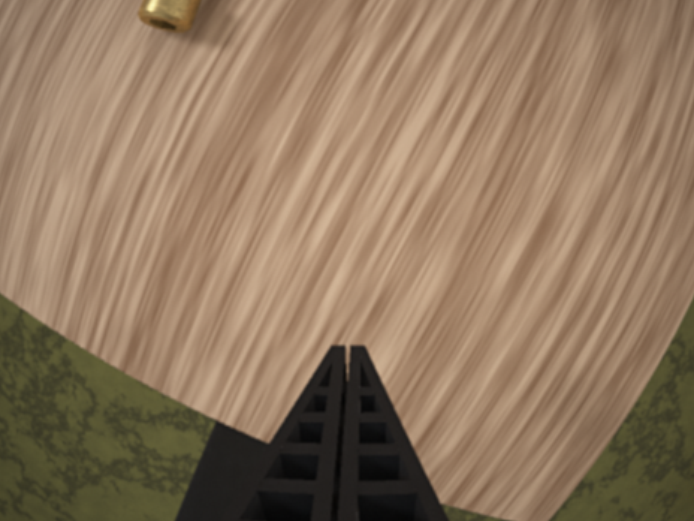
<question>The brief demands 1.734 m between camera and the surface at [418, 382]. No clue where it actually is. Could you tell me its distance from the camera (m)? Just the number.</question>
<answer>0.197</answer>
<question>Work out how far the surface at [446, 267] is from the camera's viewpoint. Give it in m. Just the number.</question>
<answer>0.187</answer>
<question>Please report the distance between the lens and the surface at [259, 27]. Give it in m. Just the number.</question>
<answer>0.165</answer>
